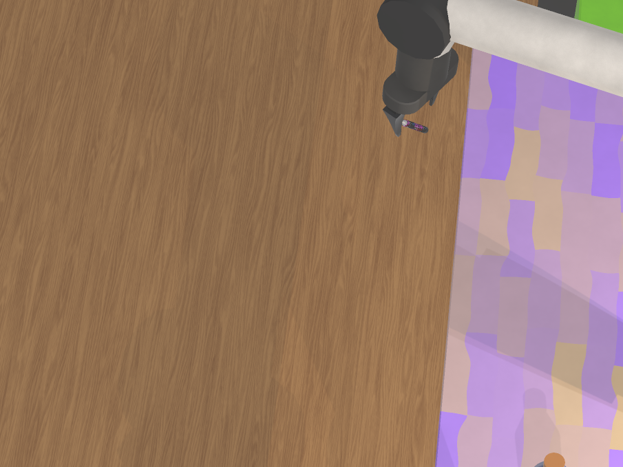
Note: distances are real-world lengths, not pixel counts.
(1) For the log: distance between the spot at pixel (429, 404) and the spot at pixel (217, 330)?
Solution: 0.43 metres
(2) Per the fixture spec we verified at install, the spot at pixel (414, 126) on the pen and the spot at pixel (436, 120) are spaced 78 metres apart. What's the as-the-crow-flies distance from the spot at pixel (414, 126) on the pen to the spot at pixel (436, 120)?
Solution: About 1.31 metres, going by the photo. Is 78 metres a typo?
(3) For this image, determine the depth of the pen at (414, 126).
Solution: 3.33 metres
